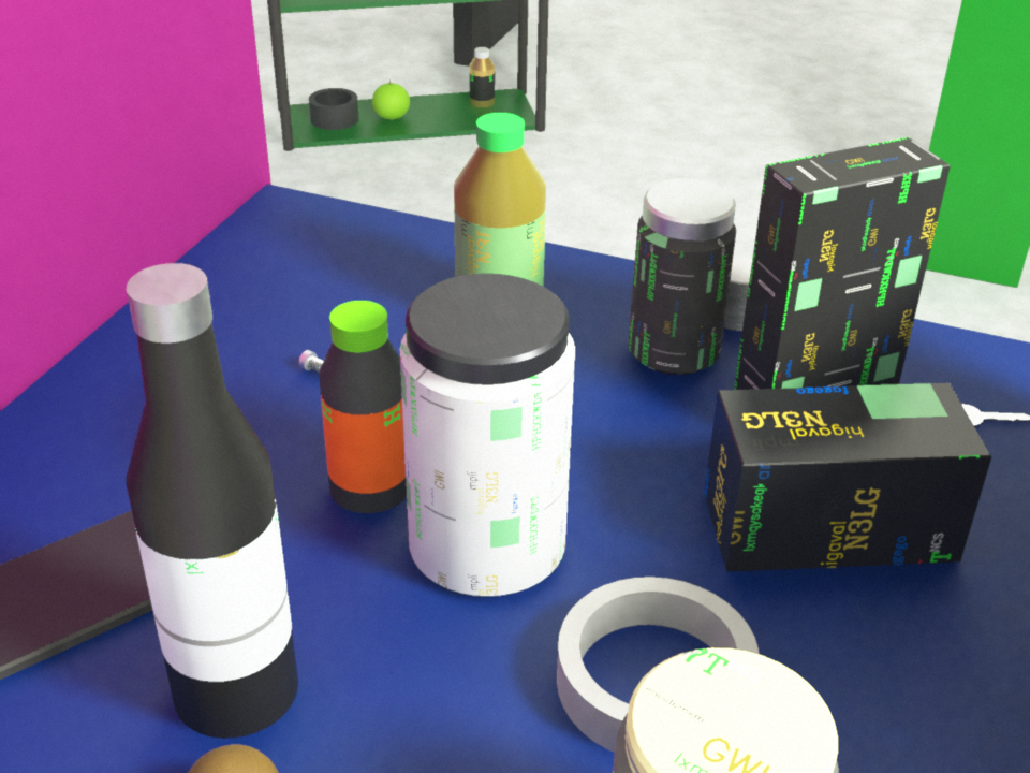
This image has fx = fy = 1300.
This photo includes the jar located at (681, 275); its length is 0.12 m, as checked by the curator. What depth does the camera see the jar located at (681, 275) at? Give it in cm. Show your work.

Physical size = 12.0 cm (from the question)
Edges: (670, 374), (692, 180)
Size in the image = sqrt((692 - 670)^2 + (374 - 180)^2) = 195 px
Distance = focal length * physical size / size in the image = 1300 * 12.0 / 195 = 80.0 cm
